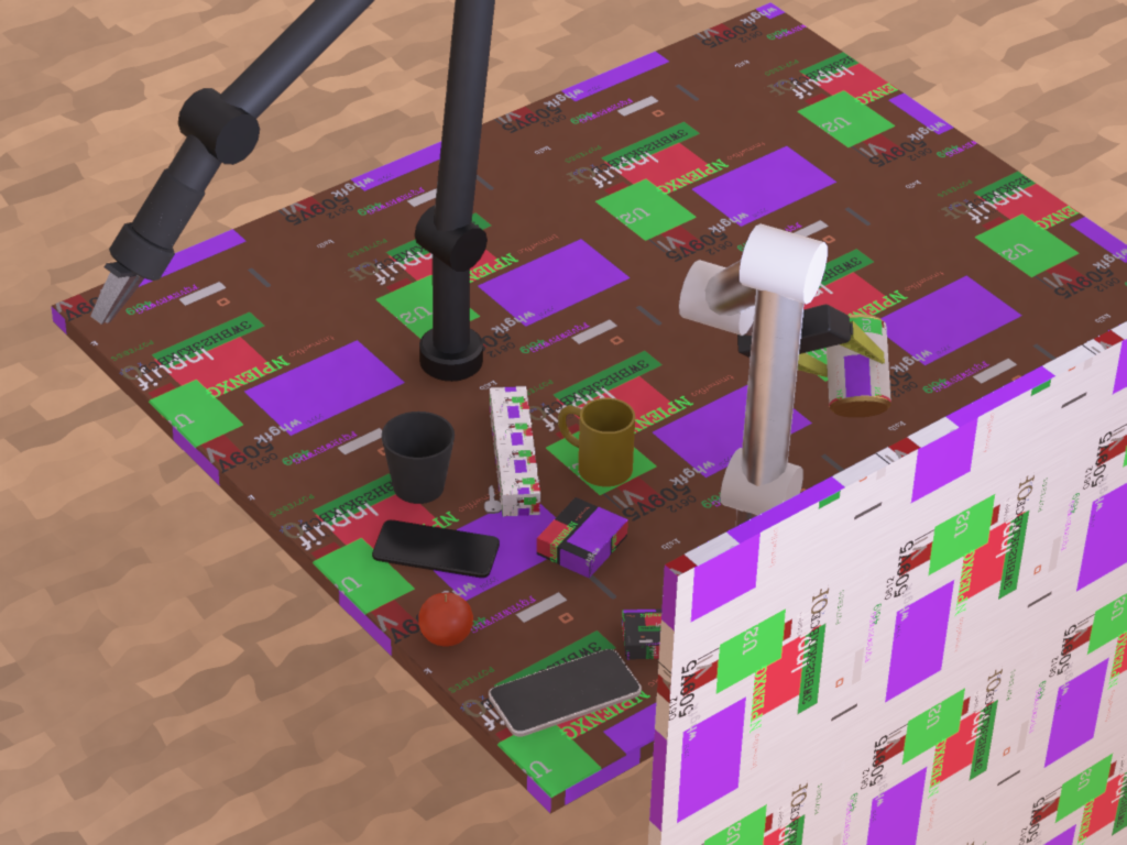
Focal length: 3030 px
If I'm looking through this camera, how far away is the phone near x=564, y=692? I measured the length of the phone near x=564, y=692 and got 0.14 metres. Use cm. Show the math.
Real size = 14.0 cm (as stated)
Edge pixels: (500, 714), (629, 670)
Size in pixels = sqrt((629 - 500)^2 + (714 - 670)^2) = 136 px
Distance = focal length * real size / size in pixels = 3030 * 14.0 / 136 = 311.9 cm
